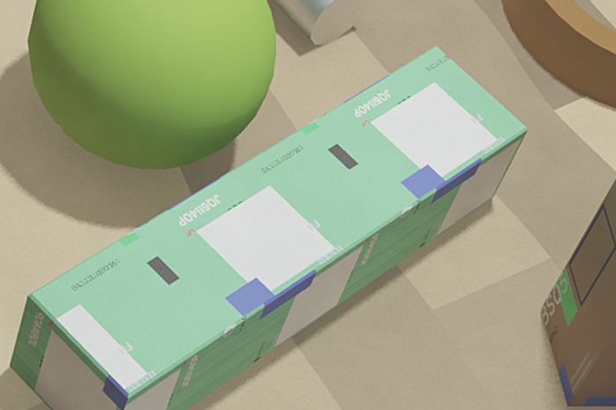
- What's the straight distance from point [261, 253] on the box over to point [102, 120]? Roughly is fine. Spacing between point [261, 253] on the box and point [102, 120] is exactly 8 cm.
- 8 cm.
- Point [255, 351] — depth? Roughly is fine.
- 80 cm.
